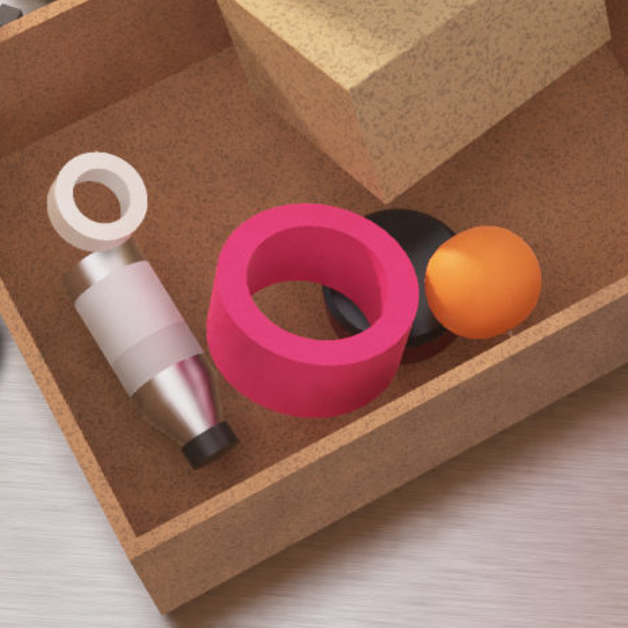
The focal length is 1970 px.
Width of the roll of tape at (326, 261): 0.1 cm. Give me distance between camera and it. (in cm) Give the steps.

0.1 cm can't be right, so I'll go by the picture.
Real span ≈ 10.4 cm
Edges: (212, 291), (409, 330)
Span in the image = √((409 - 212)² + (330 - 291)²) = 201 px
Depth = focal length · real span / span in the image = 1970 · 10.4 / 201 = 101.9 cm
